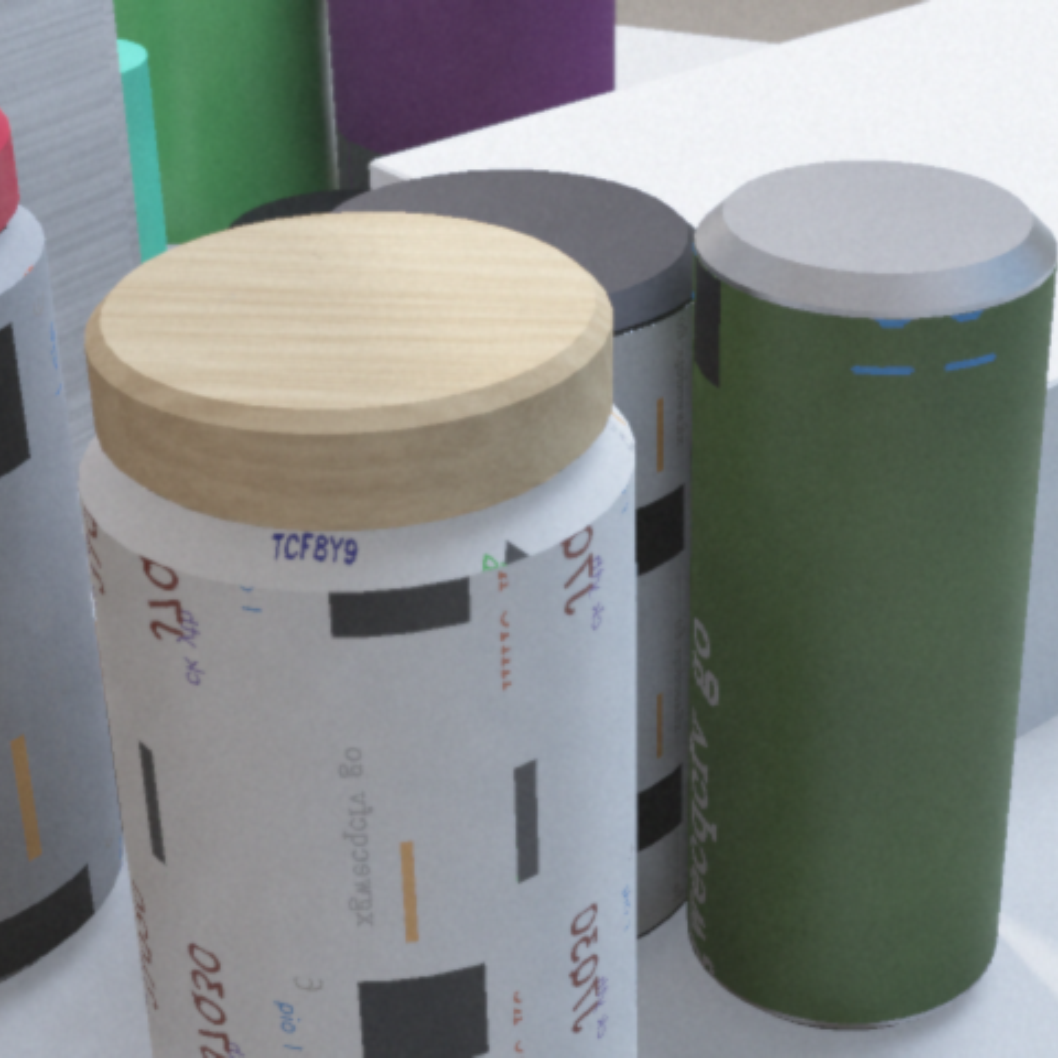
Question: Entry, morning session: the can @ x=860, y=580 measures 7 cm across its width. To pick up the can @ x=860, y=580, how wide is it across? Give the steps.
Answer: Actual size = 7.0 cm, as given
Answer: 7.0 cm
